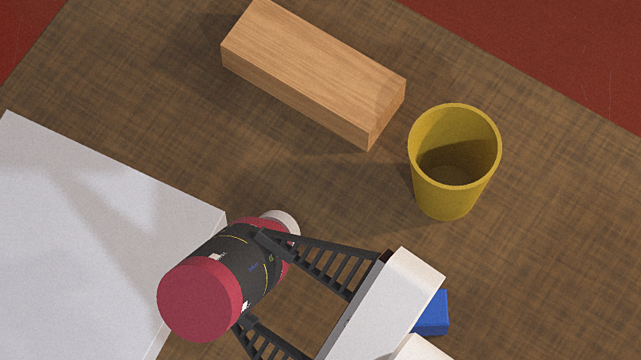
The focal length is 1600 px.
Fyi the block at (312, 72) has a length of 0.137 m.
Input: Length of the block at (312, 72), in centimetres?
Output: 13.7
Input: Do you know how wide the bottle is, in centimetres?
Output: 4.5
